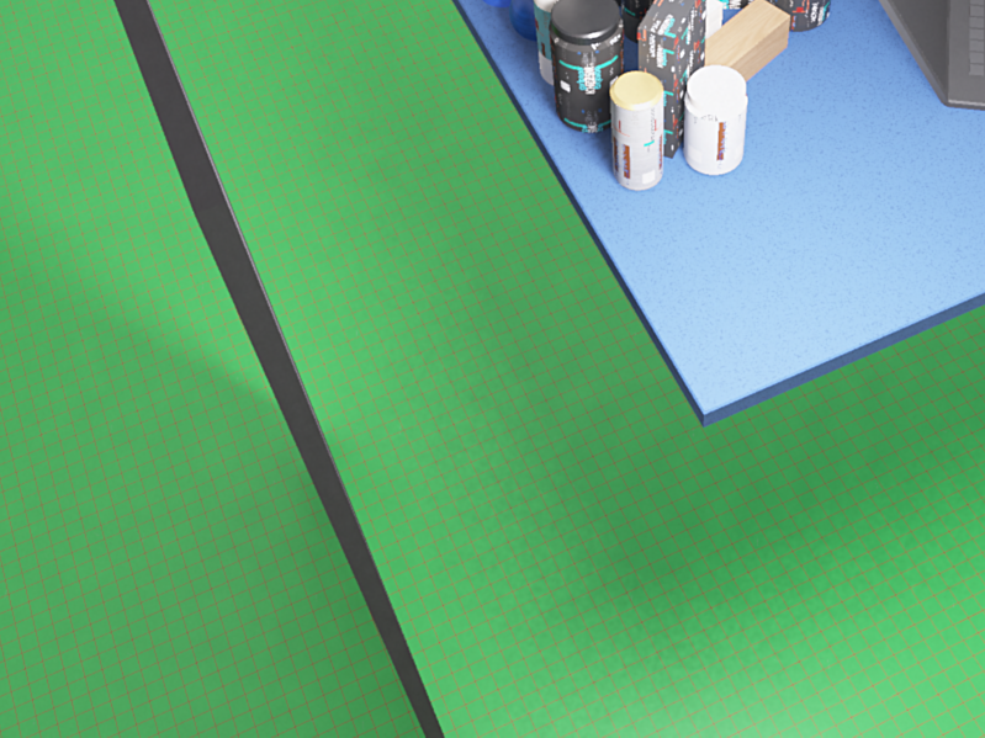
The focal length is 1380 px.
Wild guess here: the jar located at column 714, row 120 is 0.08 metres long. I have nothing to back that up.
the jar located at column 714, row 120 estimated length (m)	0.12
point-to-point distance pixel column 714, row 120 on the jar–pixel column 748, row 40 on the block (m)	0.17
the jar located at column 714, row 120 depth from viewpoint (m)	1.42
